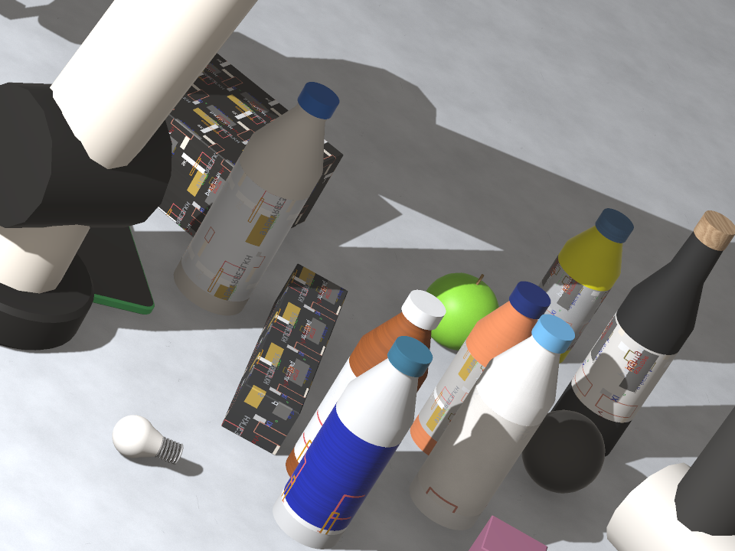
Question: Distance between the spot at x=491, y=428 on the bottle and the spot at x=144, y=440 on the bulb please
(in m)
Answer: 0.27

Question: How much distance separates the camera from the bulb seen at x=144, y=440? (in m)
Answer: 2.38

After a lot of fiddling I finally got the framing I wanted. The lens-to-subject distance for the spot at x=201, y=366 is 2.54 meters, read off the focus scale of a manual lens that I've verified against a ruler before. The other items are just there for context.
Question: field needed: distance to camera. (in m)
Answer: 2.54

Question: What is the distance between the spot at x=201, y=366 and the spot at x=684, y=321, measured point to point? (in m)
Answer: 0.4

